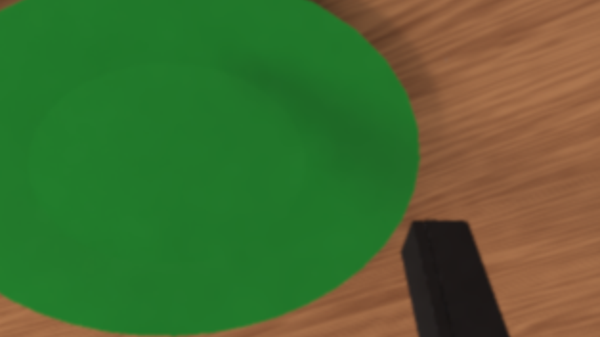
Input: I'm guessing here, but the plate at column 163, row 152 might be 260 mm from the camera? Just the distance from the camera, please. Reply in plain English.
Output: Its depth is about 279 mm.
